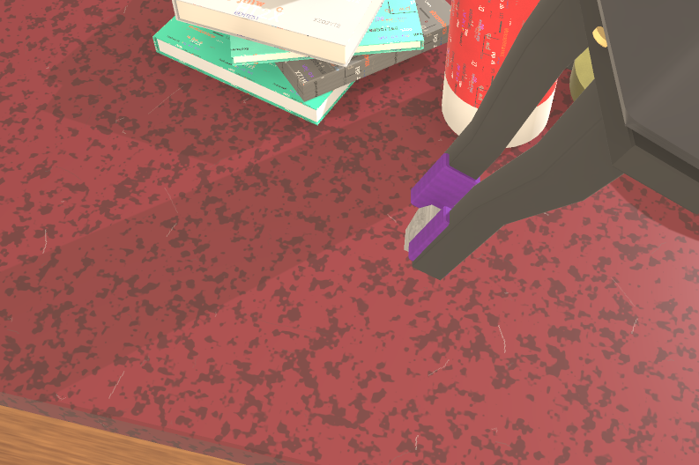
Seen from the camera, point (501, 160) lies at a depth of 72 centimeters.
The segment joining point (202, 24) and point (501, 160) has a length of 26 centimeters.
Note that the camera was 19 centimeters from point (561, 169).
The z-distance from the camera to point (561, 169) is 19 centimeters.
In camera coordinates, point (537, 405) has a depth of 59 centimeters.
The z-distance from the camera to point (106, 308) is 64 centimeters.
